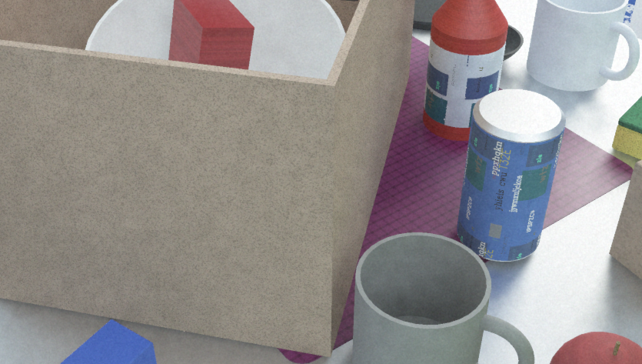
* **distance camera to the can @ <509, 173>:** 602 millimetres
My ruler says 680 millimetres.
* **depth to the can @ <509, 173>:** 680 millimetres
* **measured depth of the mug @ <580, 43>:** 930 millimetres
